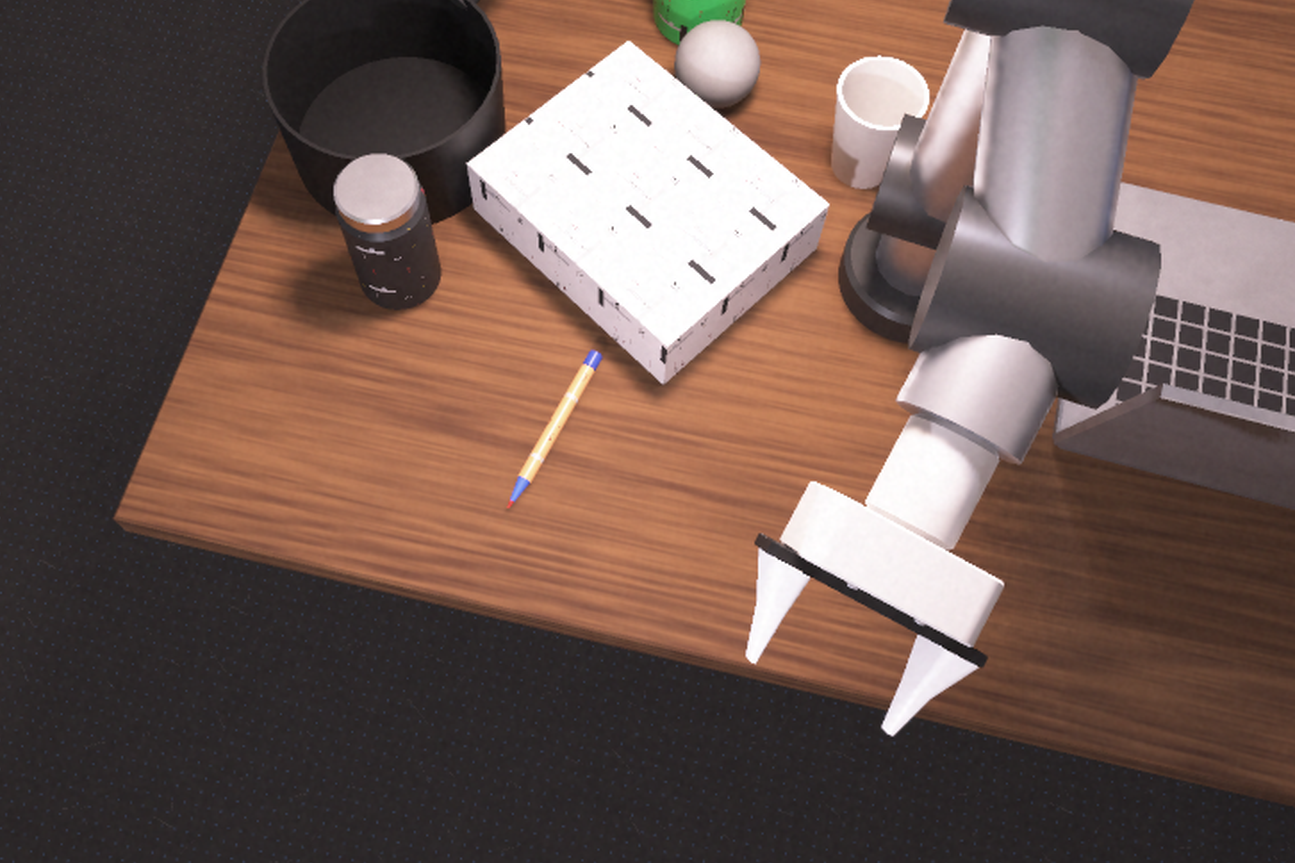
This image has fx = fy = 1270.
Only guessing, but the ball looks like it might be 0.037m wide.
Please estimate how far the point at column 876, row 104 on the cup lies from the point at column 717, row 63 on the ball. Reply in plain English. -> A straight line from the point at column 876, row 104 on the cup to the point at column 717, row 63 on the ball would be 0.124m long.
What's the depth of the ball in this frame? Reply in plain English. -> The camera depth at the ball is 0.951m.
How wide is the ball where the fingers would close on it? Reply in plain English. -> The width across the ball works out to 0.065m.
